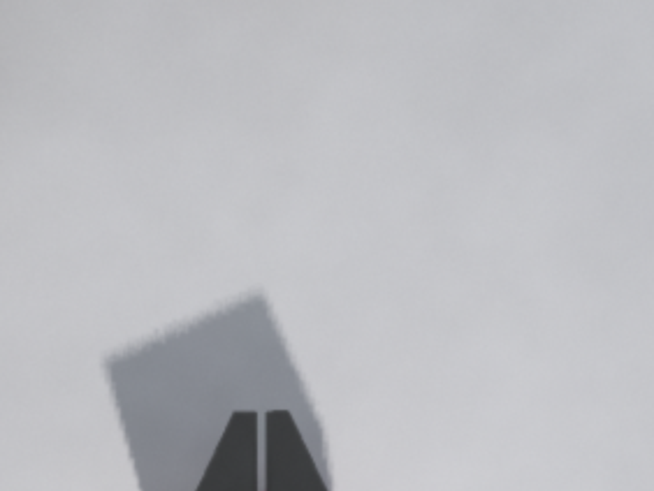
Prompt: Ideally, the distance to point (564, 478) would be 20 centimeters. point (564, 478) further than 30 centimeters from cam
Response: no

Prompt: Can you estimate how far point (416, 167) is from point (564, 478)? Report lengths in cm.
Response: The distance is about 10 centimeters.

